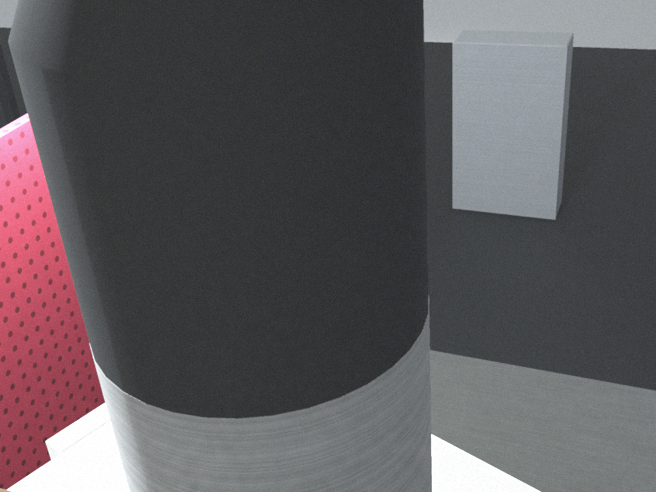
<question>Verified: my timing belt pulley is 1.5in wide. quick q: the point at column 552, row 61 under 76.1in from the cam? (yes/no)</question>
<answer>No.</answer>
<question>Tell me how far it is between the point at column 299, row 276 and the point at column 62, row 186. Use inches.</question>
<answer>2in.</answer>
